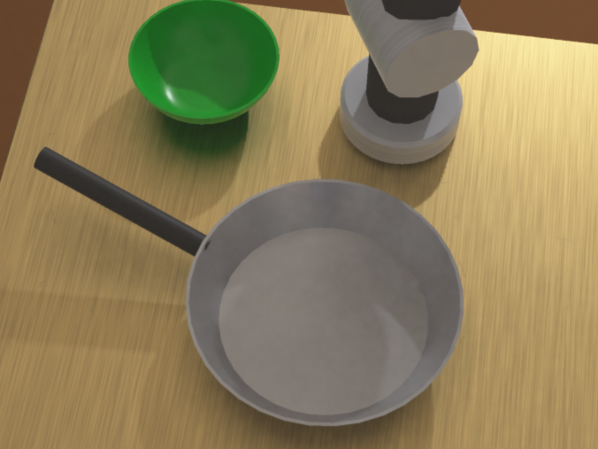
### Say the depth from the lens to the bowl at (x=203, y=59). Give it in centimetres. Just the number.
137.1

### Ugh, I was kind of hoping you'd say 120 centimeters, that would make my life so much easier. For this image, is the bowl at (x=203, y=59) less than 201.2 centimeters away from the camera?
yes

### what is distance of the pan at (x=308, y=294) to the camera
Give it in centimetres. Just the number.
123.8

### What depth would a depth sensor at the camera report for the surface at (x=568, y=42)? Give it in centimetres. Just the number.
139

